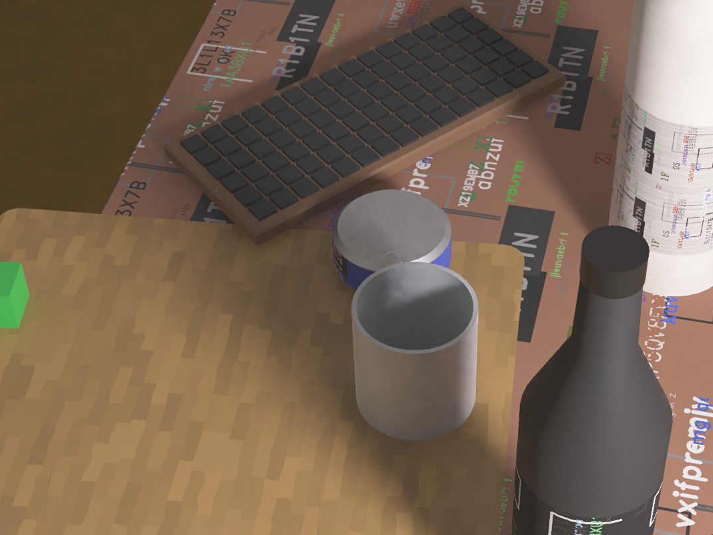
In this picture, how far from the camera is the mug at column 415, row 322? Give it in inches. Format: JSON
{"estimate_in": 40.4}
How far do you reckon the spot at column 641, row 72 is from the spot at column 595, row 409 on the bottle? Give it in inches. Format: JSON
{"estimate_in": 12.3}
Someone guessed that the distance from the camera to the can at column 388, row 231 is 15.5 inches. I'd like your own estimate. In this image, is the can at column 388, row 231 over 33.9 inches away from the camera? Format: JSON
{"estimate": true}
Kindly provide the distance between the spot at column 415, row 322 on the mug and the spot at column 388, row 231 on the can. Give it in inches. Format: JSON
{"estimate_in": 3.4}
